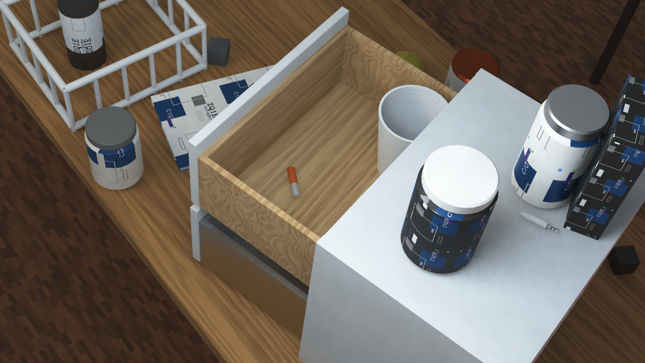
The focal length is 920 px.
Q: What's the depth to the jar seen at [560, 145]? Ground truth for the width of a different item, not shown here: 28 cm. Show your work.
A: Real span ~ 6.8 cm
Edge pixels: (529, 131), (590, 161)
Span in pixels = sqrt((590 - 529)**2 + (161 - 131)**2) = 68 px
Depth = focal length * real span / span in pixels = 920 * 6.8 / 68 = 92.0 cm
